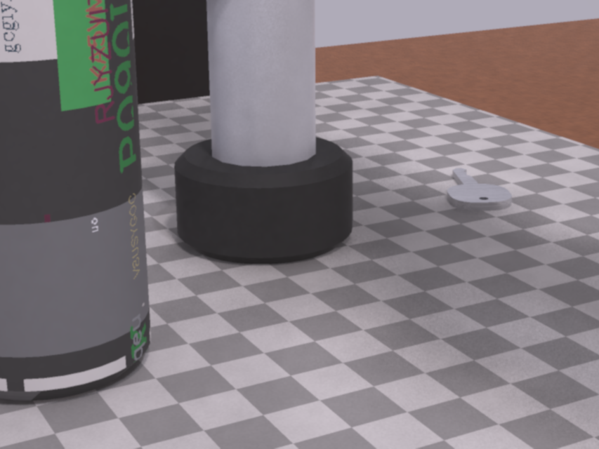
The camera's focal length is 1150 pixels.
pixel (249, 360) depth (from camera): 35.2 cm
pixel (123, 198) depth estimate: 32.2 cm
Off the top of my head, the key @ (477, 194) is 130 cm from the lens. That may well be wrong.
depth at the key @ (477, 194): 49.7 cm
